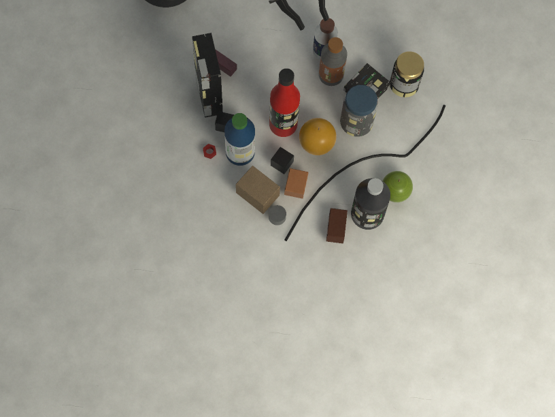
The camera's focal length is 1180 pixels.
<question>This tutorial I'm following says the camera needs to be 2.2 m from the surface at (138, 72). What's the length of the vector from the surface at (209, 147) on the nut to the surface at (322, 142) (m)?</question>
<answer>0.24 m</answer>
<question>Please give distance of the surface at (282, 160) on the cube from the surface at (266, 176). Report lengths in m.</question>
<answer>0.06 m</answer>
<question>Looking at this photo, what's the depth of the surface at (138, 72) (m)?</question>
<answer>2.53 m</answer>
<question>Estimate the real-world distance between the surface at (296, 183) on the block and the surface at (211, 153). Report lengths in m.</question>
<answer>0.19 m</answer>
